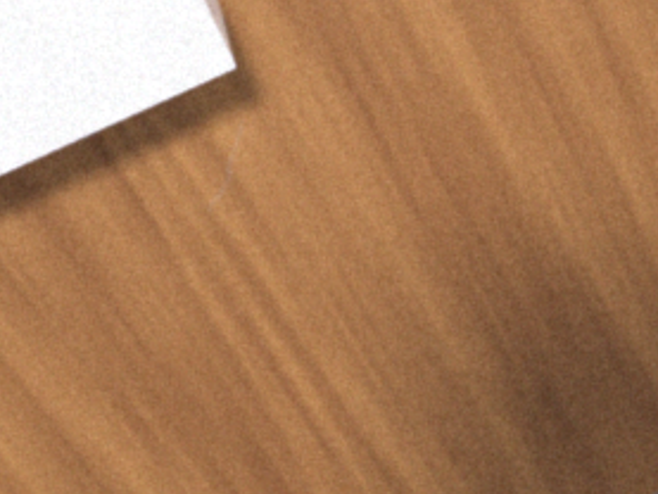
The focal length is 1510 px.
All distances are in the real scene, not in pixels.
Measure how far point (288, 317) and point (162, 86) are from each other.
A string stretched from point (288, 317) to point (162, 86) would measure 72 mm.
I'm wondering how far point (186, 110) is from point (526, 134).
Measured point to point, point (526, 134) and point (186, 110) are 64 mm apart.
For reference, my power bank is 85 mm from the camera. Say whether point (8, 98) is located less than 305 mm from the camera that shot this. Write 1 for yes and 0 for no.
1
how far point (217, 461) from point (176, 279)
Straight-line distance, point (217, 461) to point (176, 279): 44 mm.
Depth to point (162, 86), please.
The camera sees point (162, 86) at a depth of 236 mm.
